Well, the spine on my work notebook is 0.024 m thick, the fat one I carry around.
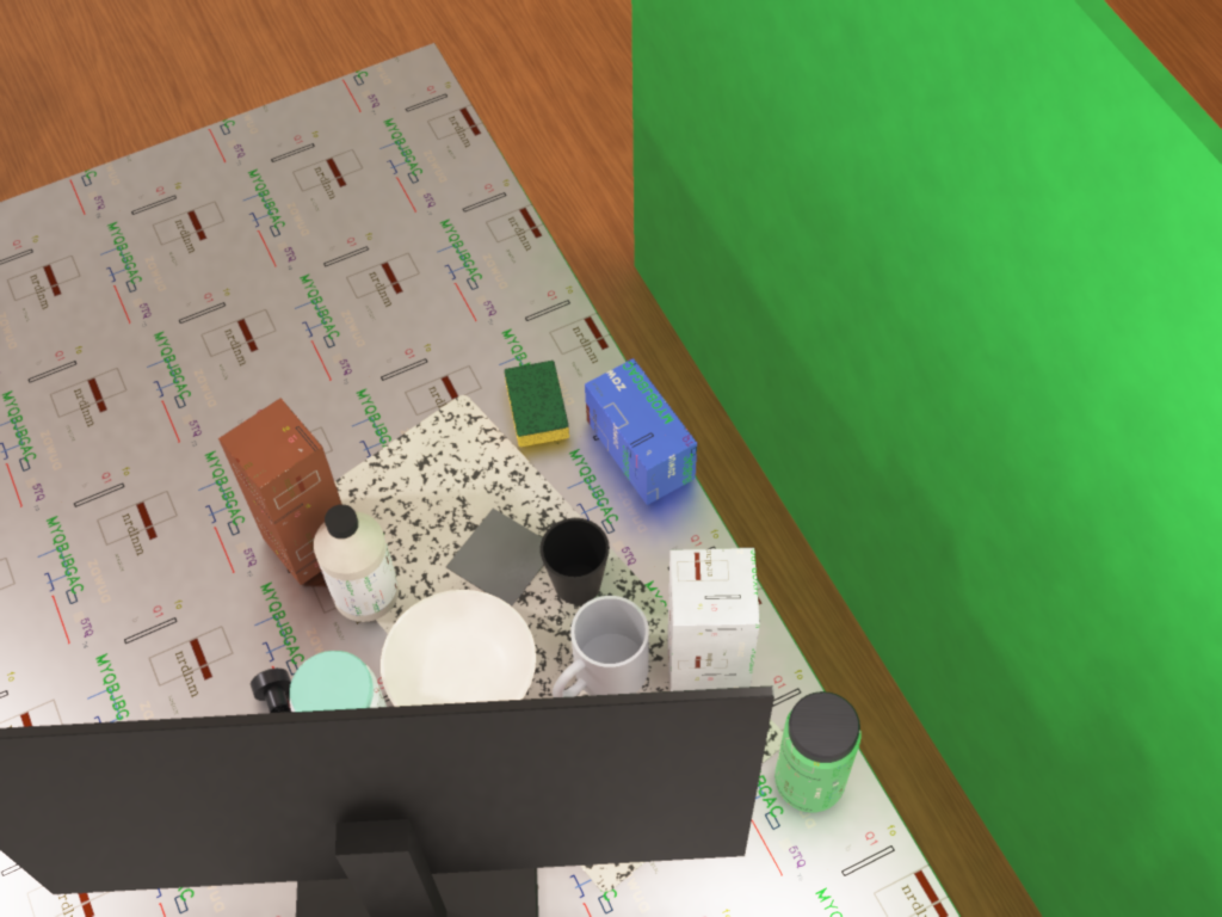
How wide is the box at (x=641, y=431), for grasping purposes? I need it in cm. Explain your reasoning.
Depth ≈ 164.8 cm
Endpoints: (610, 452), (670, 409)
Apparent size = √((670 − 610)² + (452 − 409)²) = 74 px
Focal length ≈ 1600 px
Real size = depth × apparent size ÷ focal length = 164.8 × 74 ÷ 1600 = 7.6 cm
